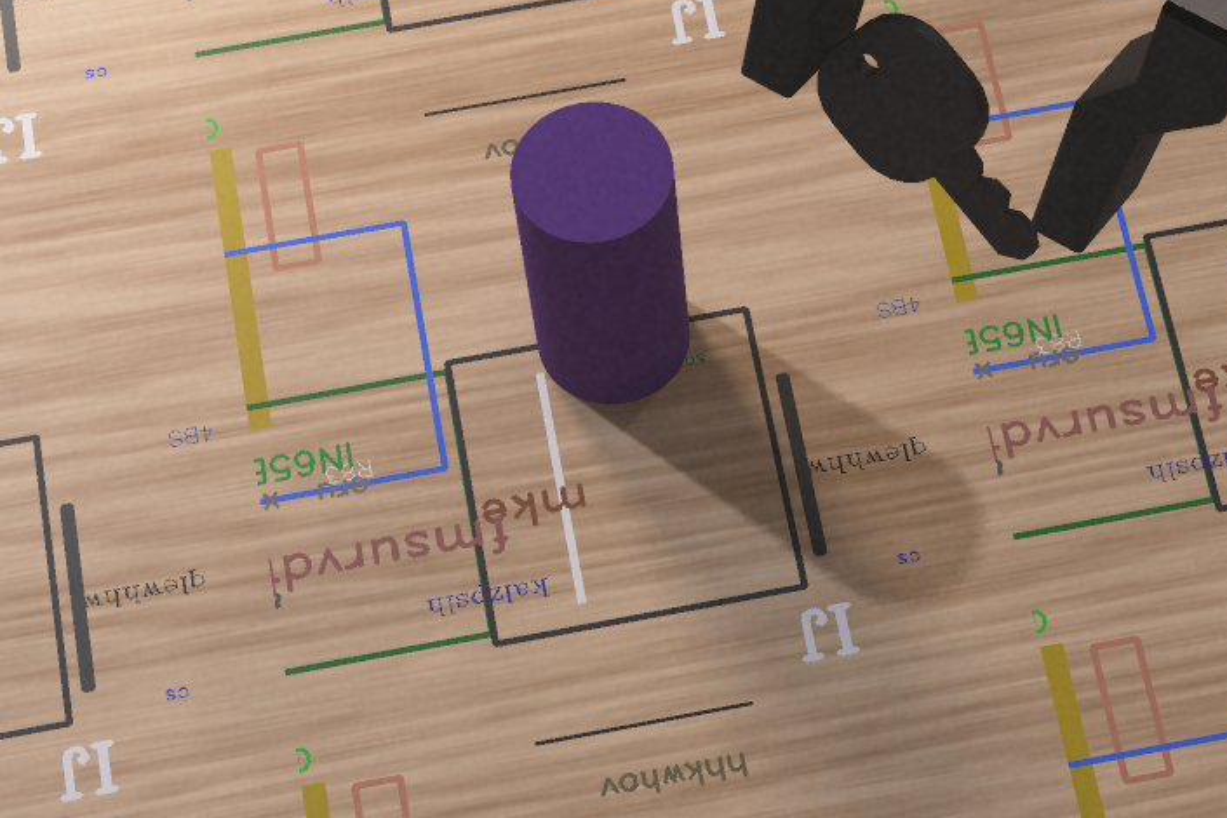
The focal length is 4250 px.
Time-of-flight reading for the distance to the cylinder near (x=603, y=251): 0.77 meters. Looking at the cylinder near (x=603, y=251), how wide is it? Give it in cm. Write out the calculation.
Depth = 77.0 cm (your figure)
Opposite edges: (525, 260), (679, 245)
Size in the image = √((679 - 525)² + (260 - 245)²) = 155 px
True size = depth × size in the image / focal length = 77.0 × 155 / 4250 = 2.8 cm
